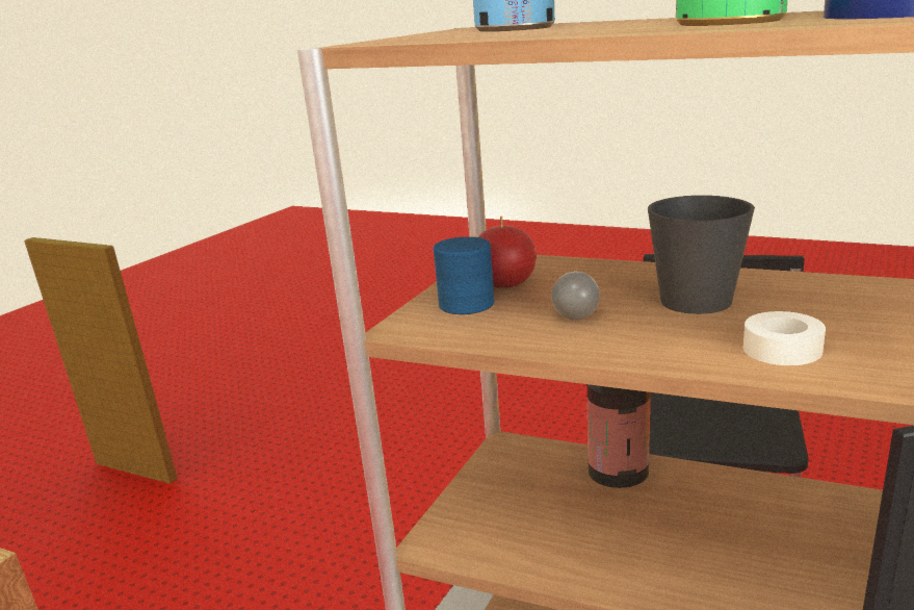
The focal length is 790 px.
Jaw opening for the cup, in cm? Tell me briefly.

I'd put it at 7 cm.

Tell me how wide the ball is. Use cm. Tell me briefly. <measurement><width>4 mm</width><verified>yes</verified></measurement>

4 mm can't be right. It looks like about 4 cm.

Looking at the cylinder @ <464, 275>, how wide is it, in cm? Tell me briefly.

Approximately 5 cm.

